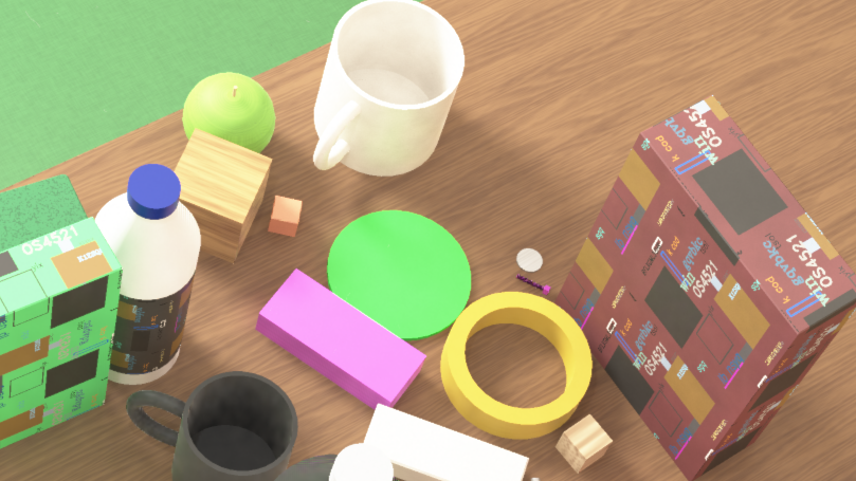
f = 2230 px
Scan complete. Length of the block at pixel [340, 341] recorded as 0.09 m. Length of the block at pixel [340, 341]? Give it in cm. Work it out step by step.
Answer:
True size = 9.0 cm (given)
Answer: 9.0 cm
